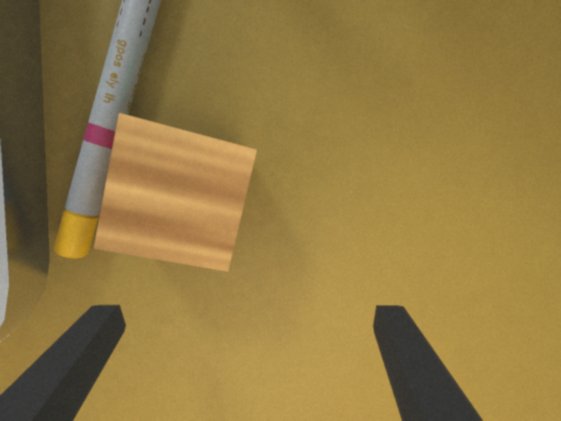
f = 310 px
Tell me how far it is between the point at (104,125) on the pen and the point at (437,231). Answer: About 0.131 m.
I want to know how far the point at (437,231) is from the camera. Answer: About 0.131 m.
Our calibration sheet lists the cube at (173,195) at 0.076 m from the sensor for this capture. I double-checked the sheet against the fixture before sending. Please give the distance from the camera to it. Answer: 0.076 m.
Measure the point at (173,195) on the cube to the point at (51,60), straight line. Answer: About 0.064 m.
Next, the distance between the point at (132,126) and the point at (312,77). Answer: About 0.067 m.
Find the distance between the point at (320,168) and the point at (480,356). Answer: About 0.121 m.
